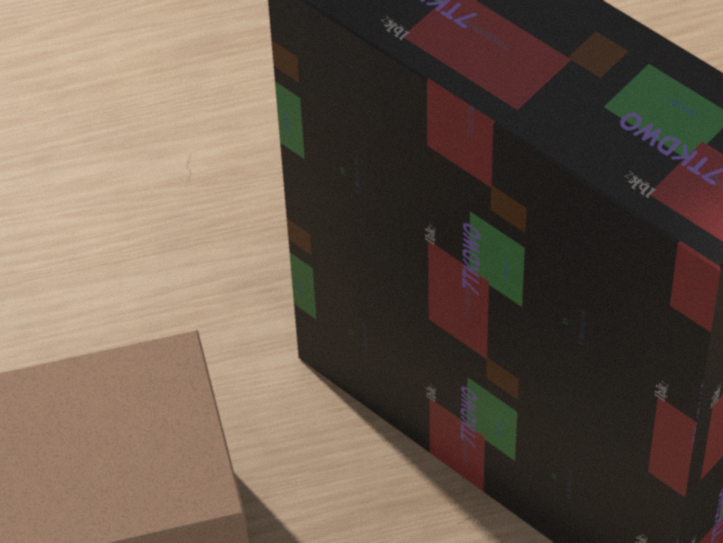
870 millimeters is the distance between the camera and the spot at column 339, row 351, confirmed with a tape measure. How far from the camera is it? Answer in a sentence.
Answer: Relative to the camera, the spot at column 339, row 351 sits at a depth of 870 millimeters.
